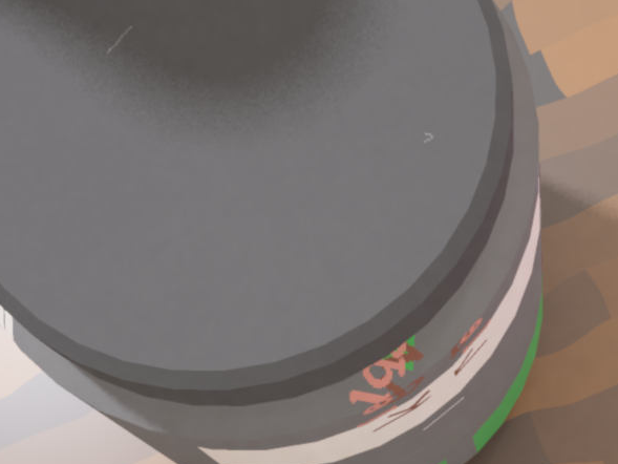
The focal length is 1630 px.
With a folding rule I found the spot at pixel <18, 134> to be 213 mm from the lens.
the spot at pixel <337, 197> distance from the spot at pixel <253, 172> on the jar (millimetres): 11
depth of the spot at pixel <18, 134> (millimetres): 213
